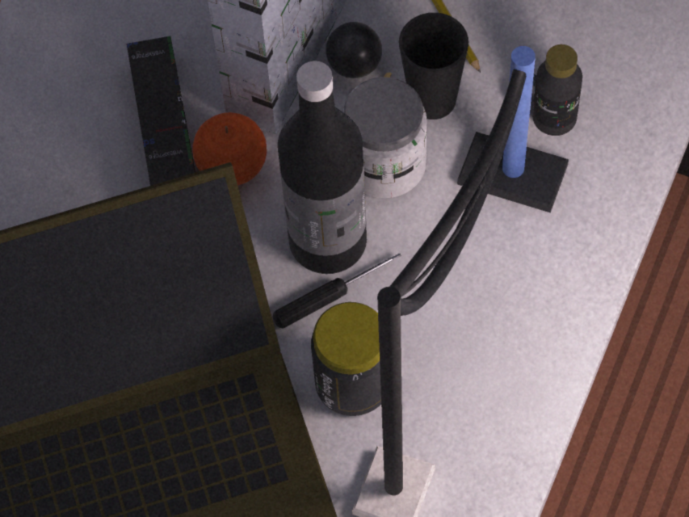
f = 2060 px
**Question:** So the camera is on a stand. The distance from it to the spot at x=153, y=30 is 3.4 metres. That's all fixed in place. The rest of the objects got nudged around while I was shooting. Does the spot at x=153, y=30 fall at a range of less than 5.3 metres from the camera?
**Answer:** yes

